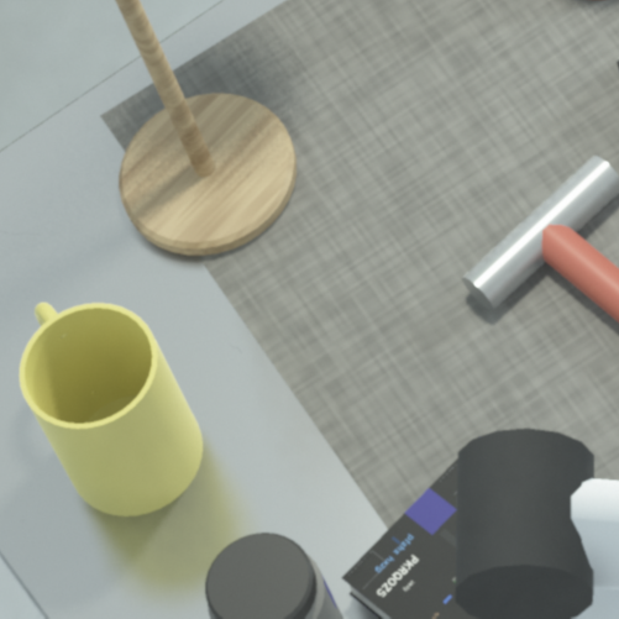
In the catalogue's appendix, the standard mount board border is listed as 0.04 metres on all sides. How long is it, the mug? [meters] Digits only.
0.13

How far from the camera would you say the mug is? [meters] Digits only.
3.29

